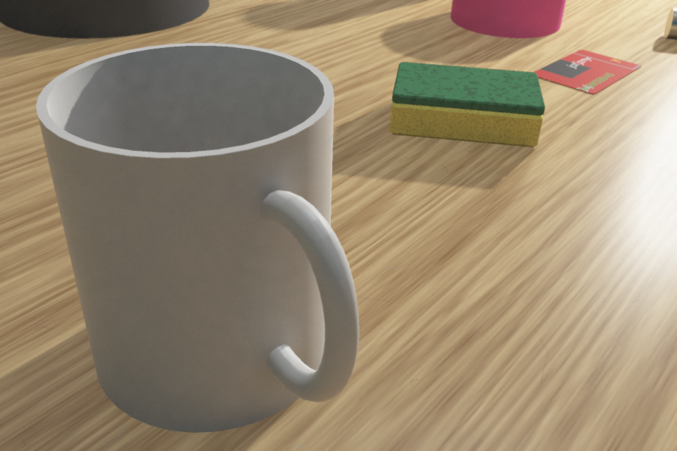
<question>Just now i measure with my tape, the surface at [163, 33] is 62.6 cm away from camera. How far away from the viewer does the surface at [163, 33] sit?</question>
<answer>62.6 cm.</answer>
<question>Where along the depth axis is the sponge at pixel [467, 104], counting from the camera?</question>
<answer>The depth is 44.3 cm.</answer>
